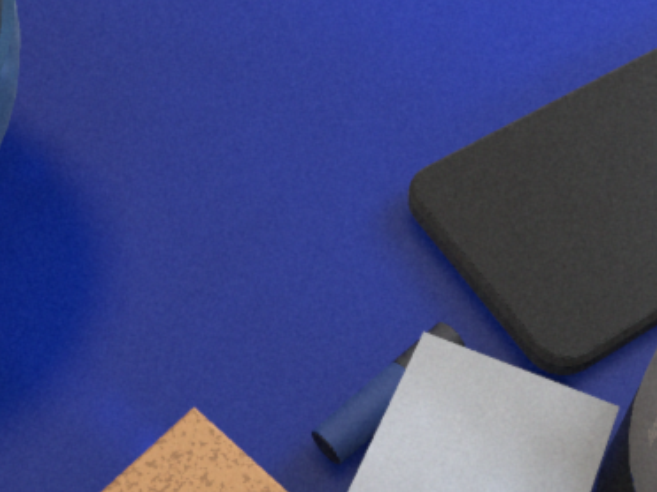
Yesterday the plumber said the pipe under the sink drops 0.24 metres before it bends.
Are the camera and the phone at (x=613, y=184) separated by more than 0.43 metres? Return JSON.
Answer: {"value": false}
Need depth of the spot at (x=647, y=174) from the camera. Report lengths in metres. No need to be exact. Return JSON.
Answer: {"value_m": 0.29}
